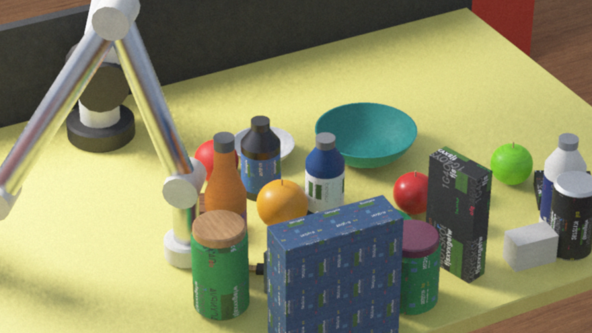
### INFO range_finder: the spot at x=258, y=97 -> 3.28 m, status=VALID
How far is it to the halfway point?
1.64 m

